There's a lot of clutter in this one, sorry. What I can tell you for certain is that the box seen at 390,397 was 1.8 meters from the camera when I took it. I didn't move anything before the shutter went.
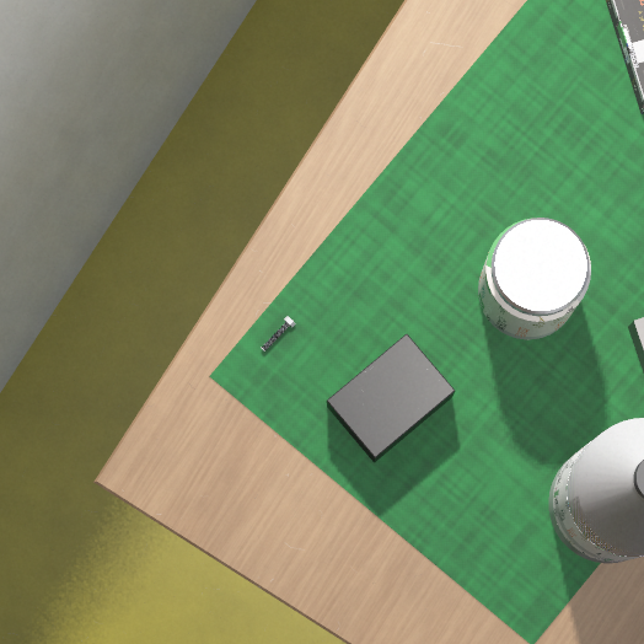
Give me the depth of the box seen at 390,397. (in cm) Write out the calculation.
Depth ≈ 180.0 cm (your figure)
There's nothing to calculate: the depth is 180.0 cm.
